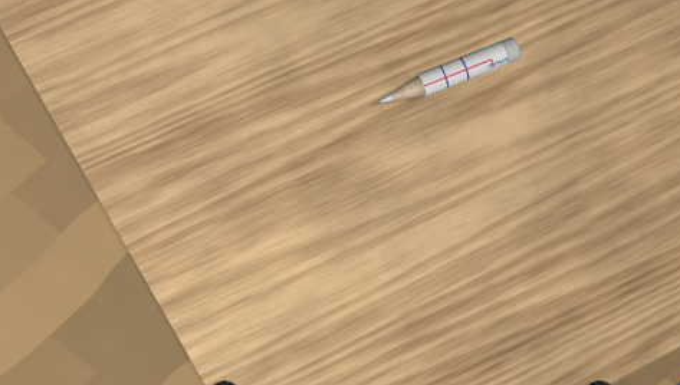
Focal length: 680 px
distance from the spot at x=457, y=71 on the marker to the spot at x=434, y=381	20.5 cm
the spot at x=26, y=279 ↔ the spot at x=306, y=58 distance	20 cm
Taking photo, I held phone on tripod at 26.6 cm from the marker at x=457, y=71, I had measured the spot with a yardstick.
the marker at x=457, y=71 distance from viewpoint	26.6 cm
